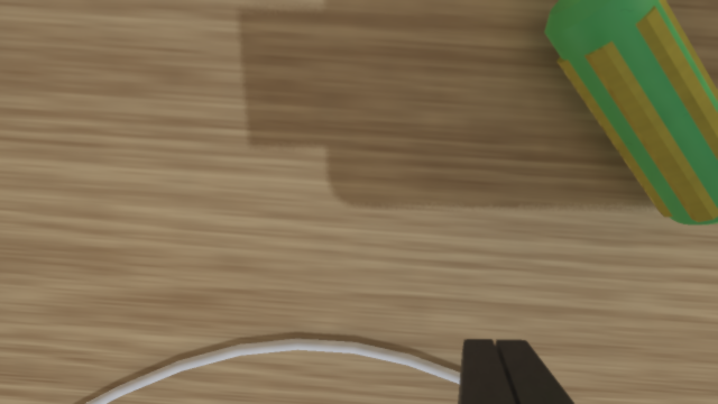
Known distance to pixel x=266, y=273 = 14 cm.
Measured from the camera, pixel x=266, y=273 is 14 cm away.
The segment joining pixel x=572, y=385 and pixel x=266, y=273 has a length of 11 cm.
